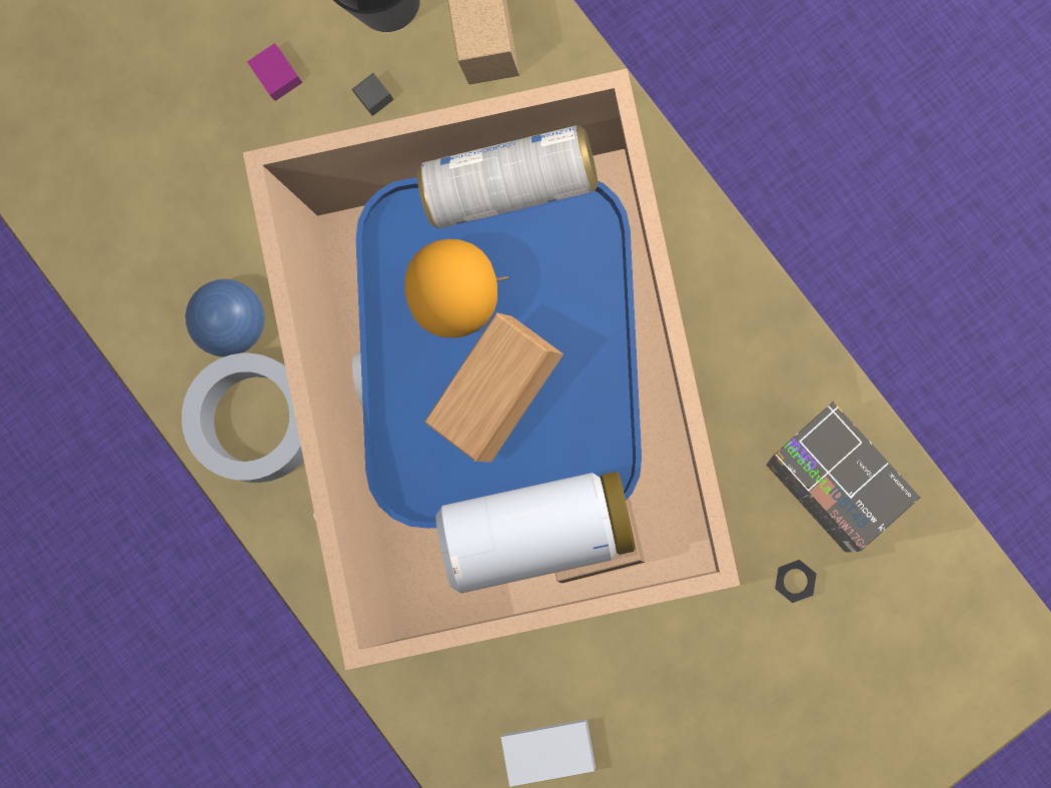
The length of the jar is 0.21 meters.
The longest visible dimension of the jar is 0.21 meters.
